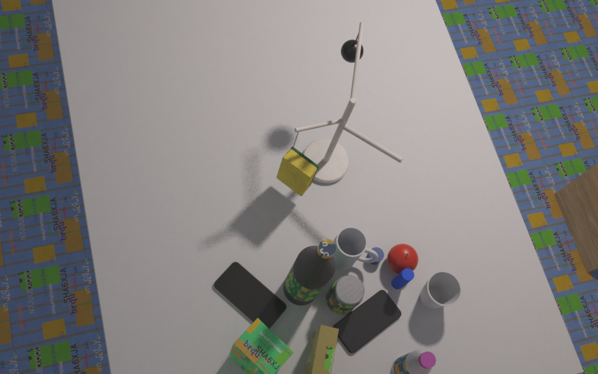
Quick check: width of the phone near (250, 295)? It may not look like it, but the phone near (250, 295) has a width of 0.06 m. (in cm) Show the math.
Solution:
Real size ≈ 6.0 cm (your figure)
Answer: 6.0 cm
